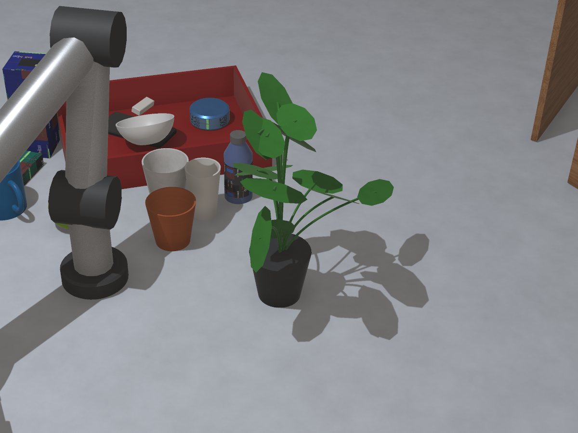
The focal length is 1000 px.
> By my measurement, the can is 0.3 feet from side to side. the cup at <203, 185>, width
around 0.2 feet
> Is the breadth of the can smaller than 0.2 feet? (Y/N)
N
